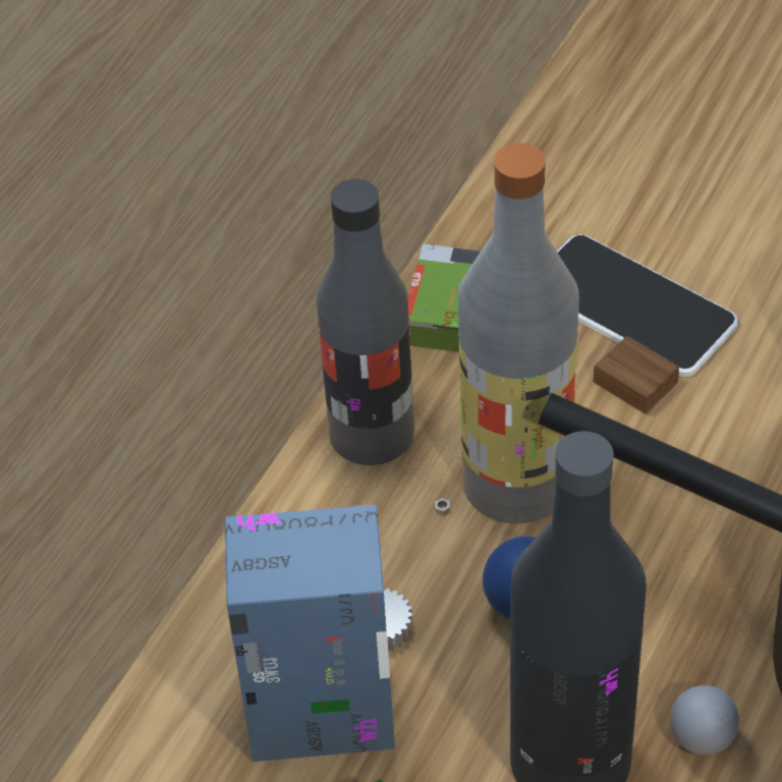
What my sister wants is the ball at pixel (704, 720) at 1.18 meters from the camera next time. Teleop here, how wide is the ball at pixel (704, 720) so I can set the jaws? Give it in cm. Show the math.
Depth ≈ 132.7 cm
Edge pixels: (670, 720), (738, 720)
Span in the image = 738 - 670 = 68 px
Focal length ≈ 2150 px
Physical span = depth · span in the image / focal length = 132.7 · 68 / 2150 = 4.2 cm
